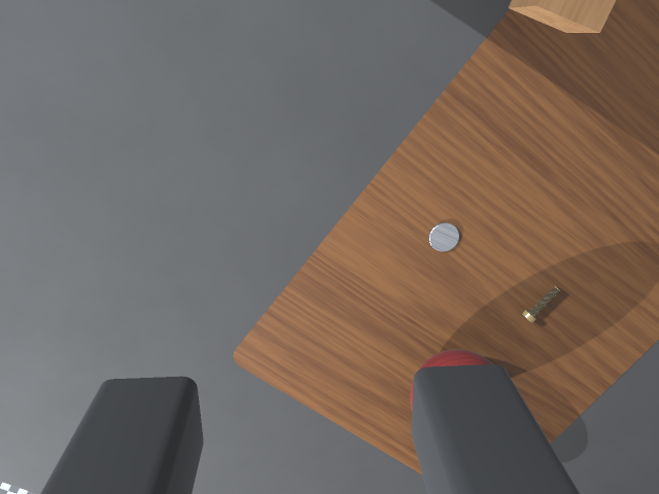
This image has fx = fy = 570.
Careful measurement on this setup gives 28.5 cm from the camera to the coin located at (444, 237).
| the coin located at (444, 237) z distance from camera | 28.5 cm |
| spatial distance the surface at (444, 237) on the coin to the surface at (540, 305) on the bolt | 6.5 cm |
